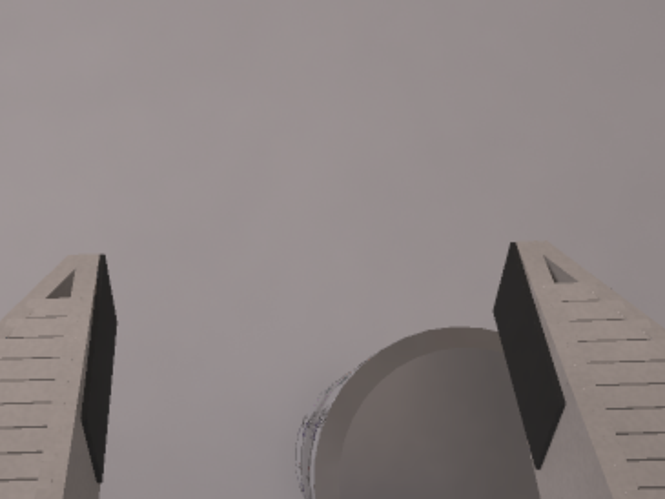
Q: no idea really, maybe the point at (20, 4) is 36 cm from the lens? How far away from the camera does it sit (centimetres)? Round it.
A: 31 cm
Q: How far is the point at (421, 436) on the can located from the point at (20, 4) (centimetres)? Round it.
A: 23 cm
